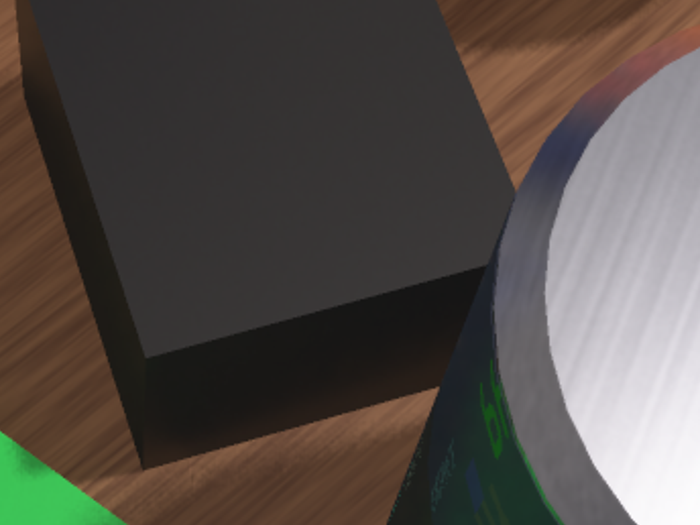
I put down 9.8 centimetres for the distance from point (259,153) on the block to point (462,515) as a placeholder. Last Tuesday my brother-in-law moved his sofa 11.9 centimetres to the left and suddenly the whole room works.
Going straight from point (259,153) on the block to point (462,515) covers 7.4 centimetres.
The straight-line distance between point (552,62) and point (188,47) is 7.8 centimetres.
